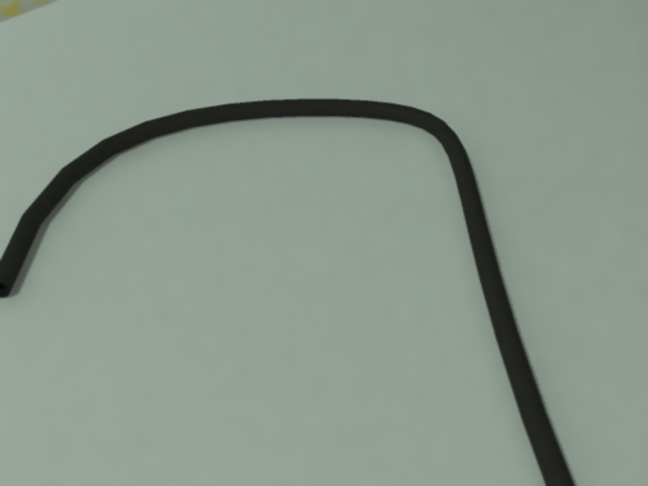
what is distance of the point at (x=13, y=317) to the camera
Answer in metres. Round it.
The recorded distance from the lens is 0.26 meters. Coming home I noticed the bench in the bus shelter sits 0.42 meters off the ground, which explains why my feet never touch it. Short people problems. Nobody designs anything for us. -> 0.26 meters.
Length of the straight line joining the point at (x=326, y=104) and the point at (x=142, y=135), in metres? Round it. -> 0.07 meters.
